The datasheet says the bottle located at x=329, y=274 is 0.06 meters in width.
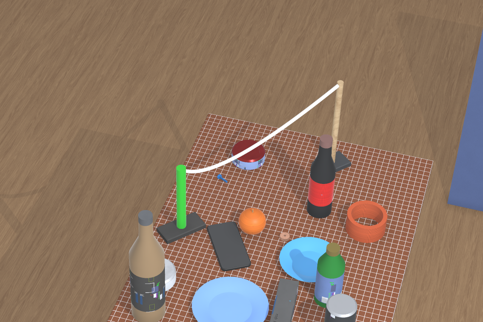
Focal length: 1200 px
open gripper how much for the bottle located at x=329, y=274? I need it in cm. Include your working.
True span ≈ 6.0 cm (given)
No estimate is needed, so the answer is 6.0 cm.
